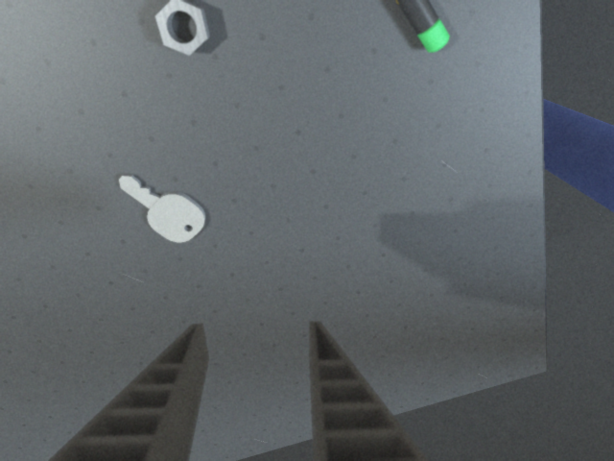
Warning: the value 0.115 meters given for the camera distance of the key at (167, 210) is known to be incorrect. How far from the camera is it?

0.181 meters

